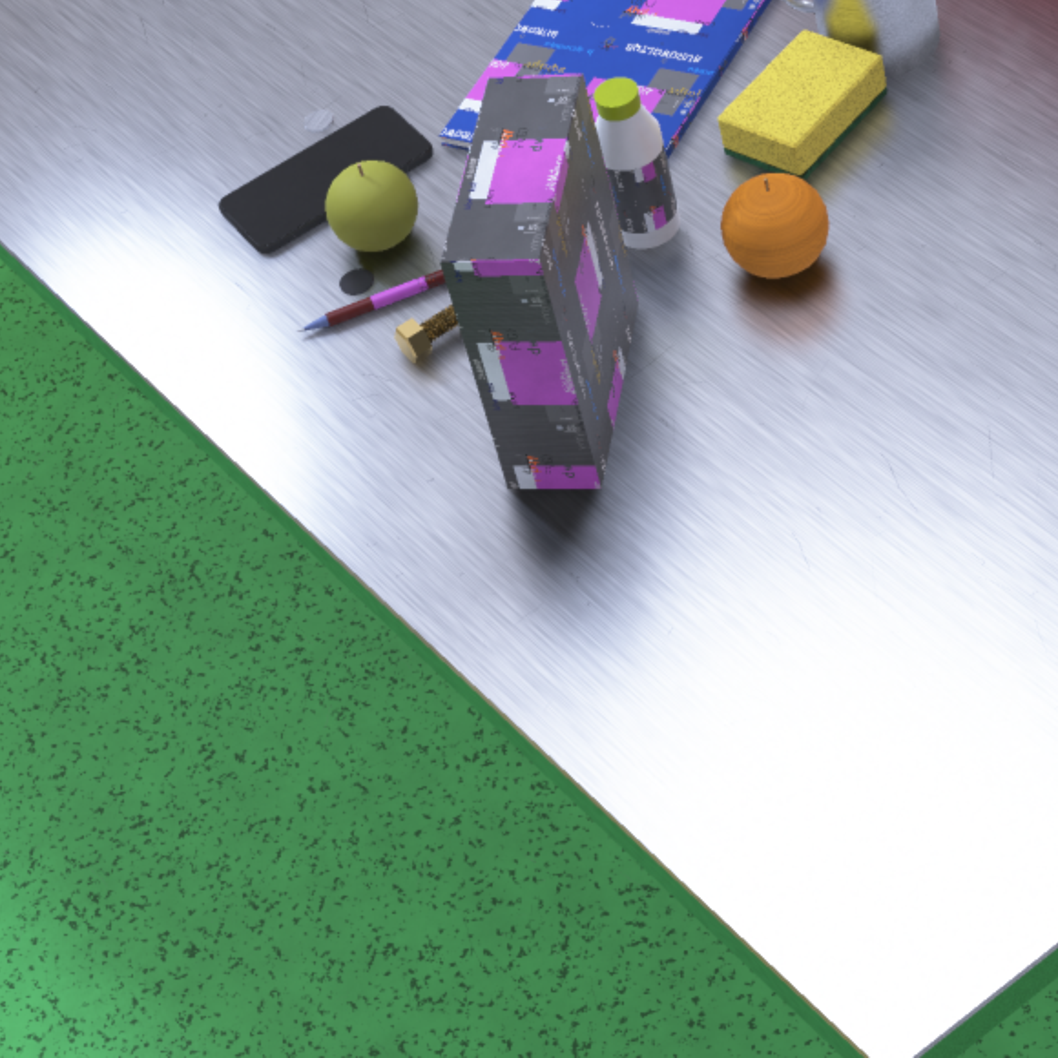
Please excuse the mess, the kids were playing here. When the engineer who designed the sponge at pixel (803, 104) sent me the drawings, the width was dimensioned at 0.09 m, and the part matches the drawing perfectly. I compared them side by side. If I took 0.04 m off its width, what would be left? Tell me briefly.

That would be 0.05 m.

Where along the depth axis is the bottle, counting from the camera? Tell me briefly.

2.56 m from the camera.

